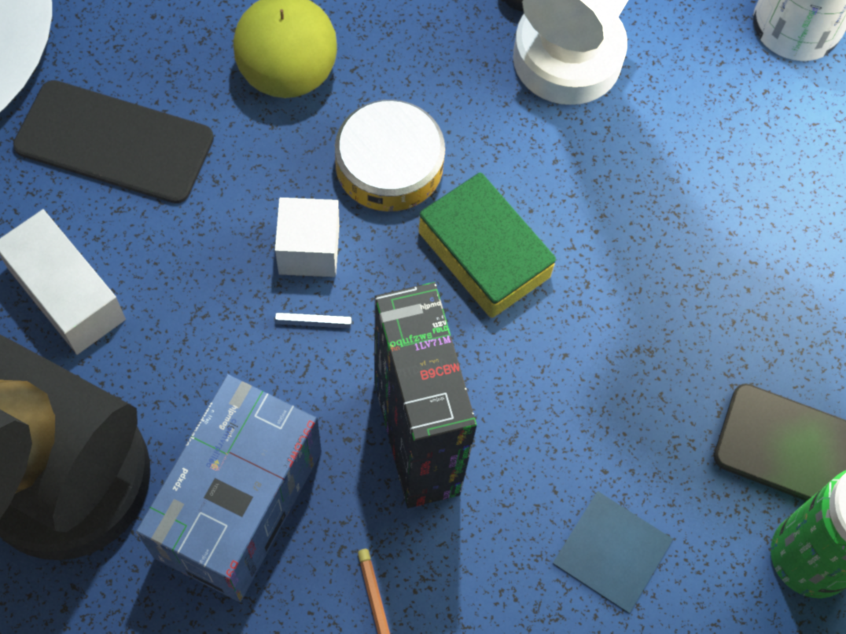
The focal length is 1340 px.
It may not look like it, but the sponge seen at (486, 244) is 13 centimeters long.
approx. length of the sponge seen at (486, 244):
13 centimeters
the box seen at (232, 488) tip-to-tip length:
17.8 centimeters
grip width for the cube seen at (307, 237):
6 centimeters
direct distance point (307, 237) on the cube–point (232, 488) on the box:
27.9 centimeters
